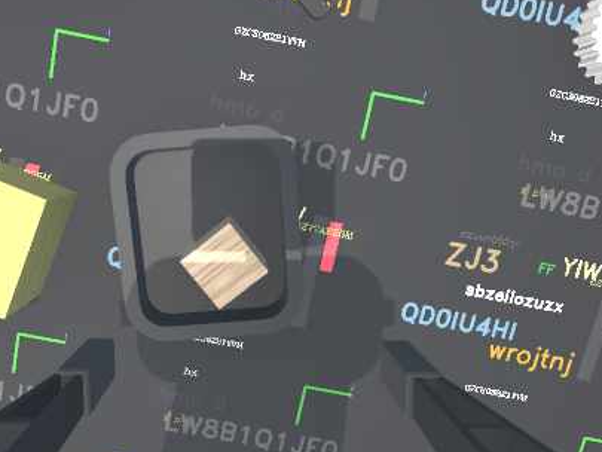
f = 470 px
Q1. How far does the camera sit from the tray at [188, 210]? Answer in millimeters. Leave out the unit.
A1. 254

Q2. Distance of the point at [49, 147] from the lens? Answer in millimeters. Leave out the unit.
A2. 241

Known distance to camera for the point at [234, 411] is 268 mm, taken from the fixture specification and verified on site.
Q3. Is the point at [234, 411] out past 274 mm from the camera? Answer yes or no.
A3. No

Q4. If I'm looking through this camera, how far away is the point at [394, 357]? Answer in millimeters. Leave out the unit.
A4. 121

